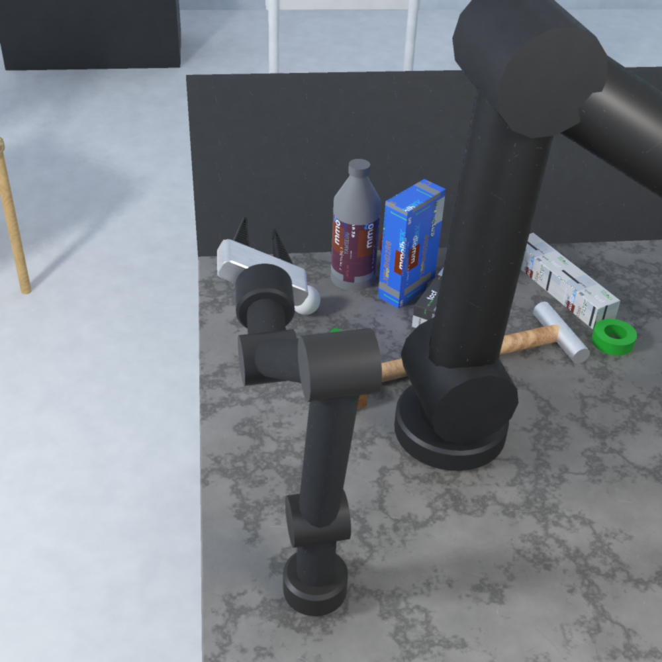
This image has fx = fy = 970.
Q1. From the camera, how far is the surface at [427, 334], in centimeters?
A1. 116.9 cm

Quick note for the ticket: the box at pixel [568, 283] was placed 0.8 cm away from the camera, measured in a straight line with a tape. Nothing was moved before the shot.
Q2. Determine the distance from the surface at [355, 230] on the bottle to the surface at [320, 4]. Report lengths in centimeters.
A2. 143.1 cm

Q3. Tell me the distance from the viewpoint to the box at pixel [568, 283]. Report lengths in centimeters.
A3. It looks closer to 142.5 cm, so I'd double-check that 0.8 cm.

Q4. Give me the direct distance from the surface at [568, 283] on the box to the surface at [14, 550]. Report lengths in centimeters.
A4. 127.1 cm

